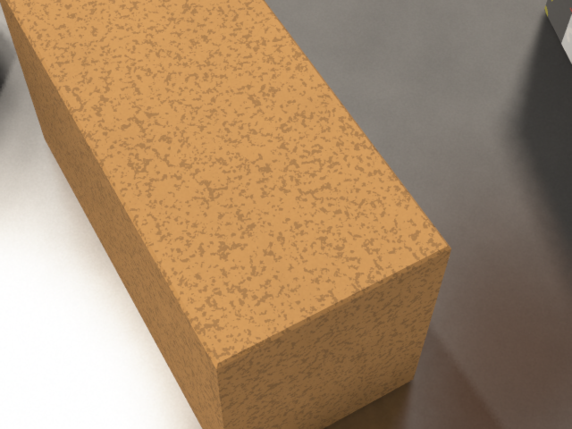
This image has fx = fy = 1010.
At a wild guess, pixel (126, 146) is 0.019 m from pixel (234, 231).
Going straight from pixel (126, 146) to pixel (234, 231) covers 0.039 m.
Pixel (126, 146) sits 0.263 m from the camera.
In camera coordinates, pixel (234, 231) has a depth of 0.25 m.
